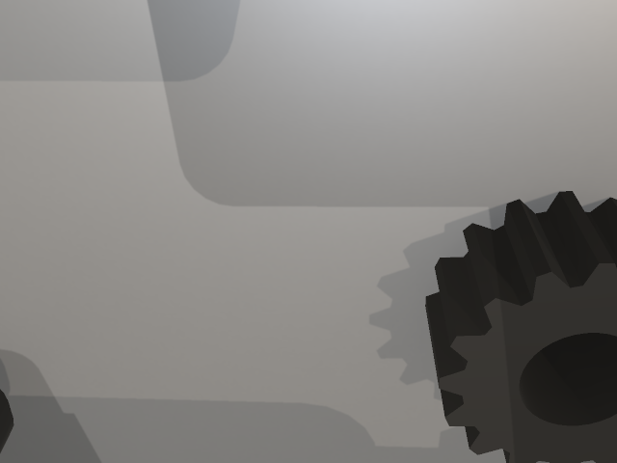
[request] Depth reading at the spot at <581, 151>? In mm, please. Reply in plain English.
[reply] 84 mm, roughly.
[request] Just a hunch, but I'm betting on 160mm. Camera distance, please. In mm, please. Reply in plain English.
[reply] Looks like 84 mm.
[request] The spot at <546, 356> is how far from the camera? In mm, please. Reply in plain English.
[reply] Maybe 97 mm.
